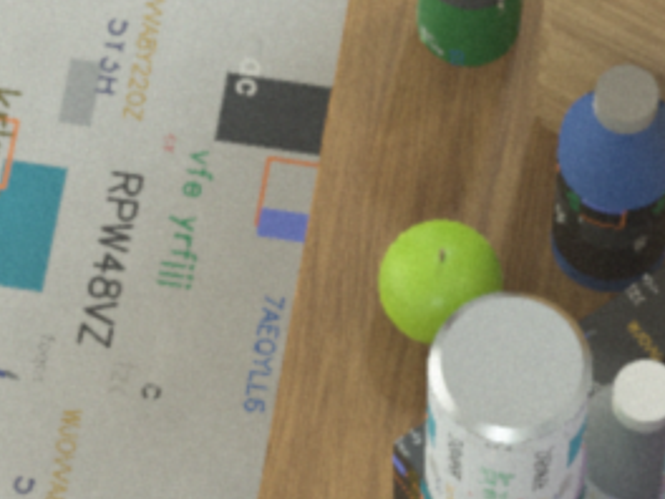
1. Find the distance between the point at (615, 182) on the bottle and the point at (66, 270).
1.07 metres
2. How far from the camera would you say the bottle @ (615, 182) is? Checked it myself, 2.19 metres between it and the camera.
2.19 metres
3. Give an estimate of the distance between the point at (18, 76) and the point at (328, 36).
0.22 metres
